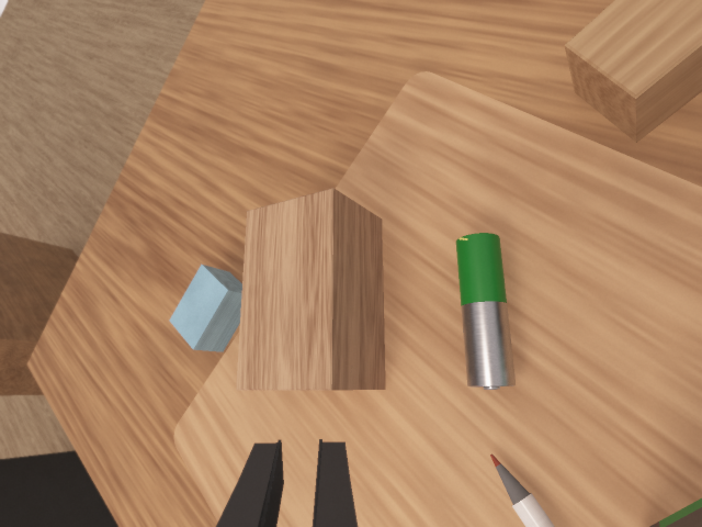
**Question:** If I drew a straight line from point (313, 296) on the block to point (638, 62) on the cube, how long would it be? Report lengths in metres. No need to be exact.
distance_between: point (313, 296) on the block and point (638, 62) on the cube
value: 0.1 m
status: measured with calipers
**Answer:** 0.1 m

